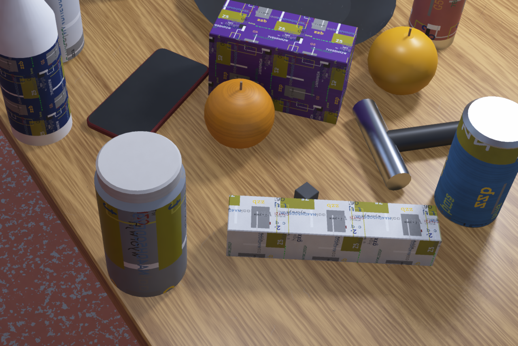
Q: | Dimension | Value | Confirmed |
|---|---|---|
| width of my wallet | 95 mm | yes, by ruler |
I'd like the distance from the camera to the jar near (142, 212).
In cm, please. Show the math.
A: Real span ≈ 7.0 cm
Edge pixels: (99, 215), (185, 213)
Apparent span = √((185 − 99)² + (215 − 213)²) = 86 px
Focal length ≈ 780 px
Depth = focal length × real span ÷ apparent span = 780 × 7.0 ÷ 86 = 63.5 cm
